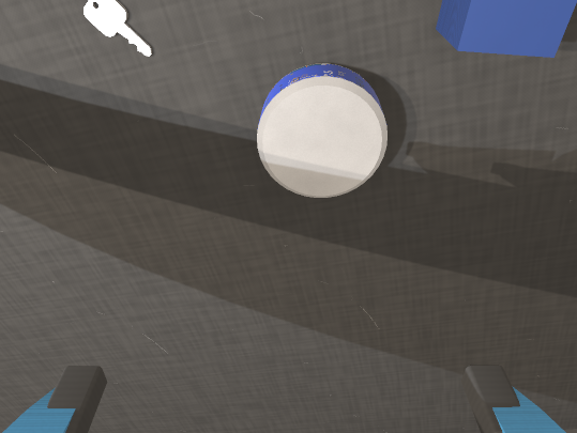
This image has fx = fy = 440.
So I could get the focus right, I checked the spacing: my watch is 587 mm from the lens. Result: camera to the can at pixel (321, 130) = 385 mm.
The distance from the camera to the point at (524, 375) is 640 mm.
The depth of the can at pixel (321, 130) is 385 mm.
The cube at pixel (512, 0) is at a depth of 303 mm.
